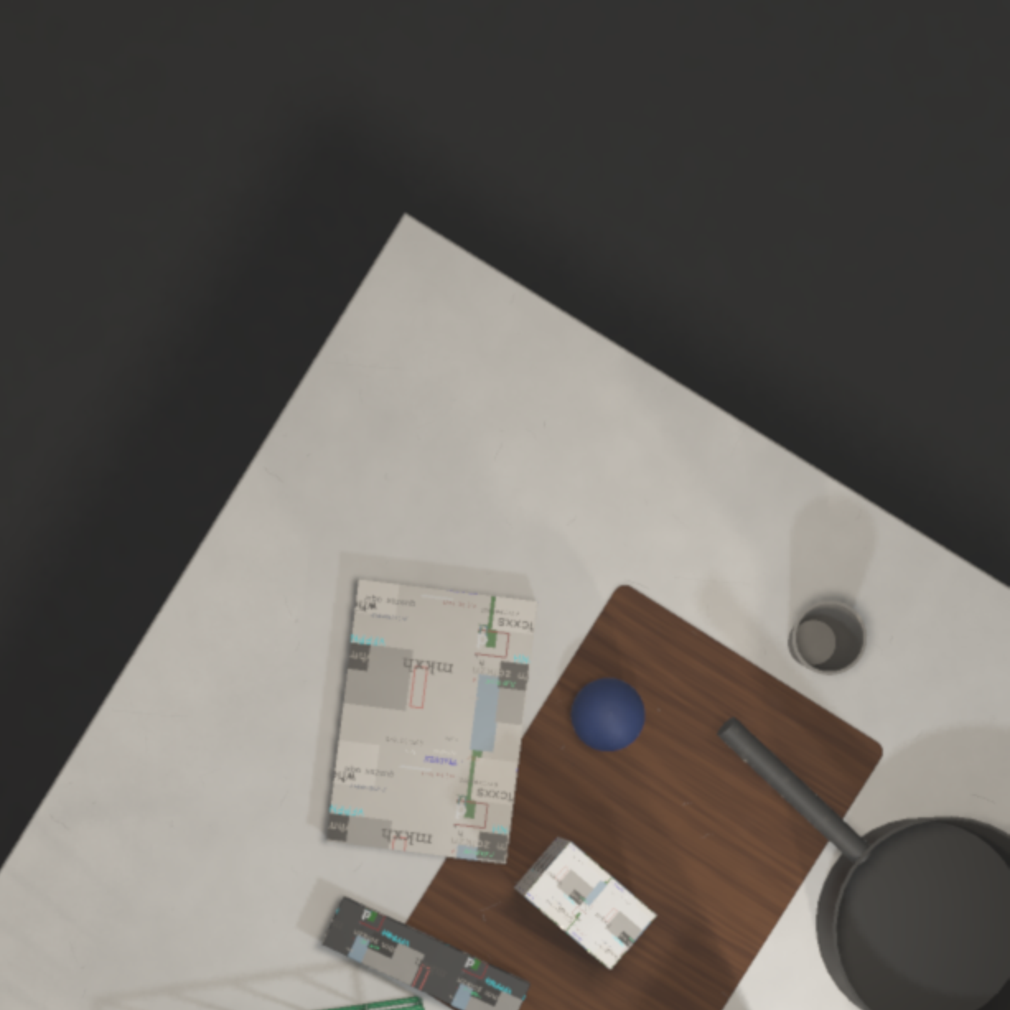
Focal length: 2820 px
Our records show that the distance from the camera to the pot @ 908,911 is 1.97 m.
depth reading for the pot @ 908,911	1.97 m
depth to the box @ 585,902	1.85 m
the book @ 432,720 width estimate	0.12 m
